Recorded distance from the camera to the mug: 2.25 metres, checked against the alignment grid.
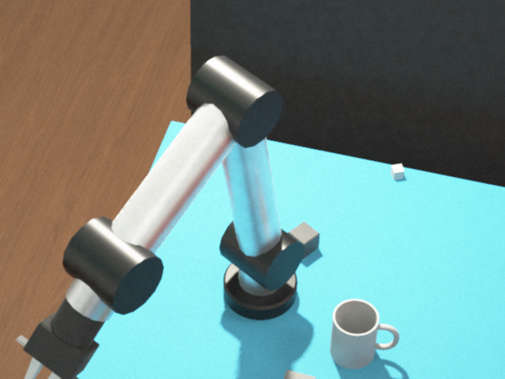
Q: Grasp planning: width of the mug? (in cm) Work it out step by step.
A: Distance = 225.0 cm (given)
Opposite edges: (333, 359), (378, 314)
Apparent size = sqrt((378 - 333)**2 + (359 - 314)**2) = 64 px
Focal length ~ 1510 px
True size = distance * apparent size / focal length = 225.0 * 64 / 1510 = 9.5 cm
